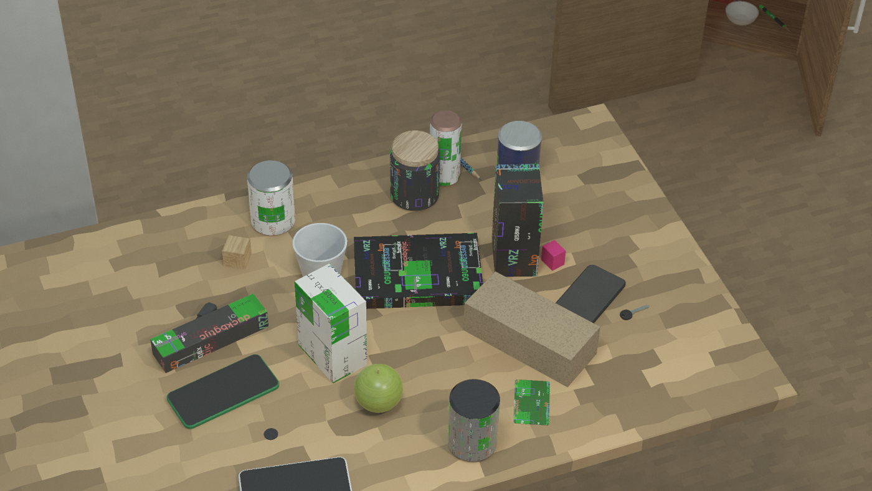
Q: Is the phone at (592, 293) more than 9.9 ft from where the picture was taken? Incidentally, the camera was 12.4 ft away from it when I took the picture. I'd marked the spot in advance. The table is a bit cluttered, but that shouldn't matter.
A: yes
